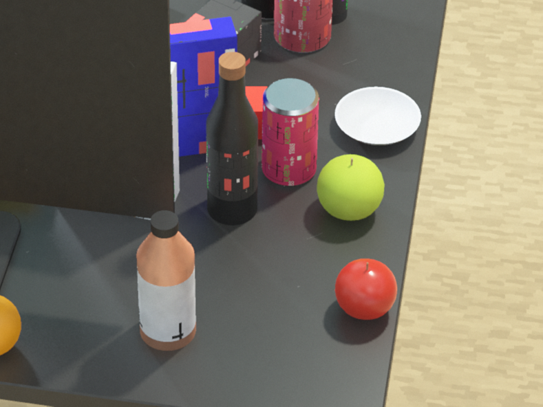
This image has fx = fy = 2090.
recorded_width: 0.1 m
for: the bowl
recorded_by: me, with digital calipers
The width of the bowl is 0.1 m.
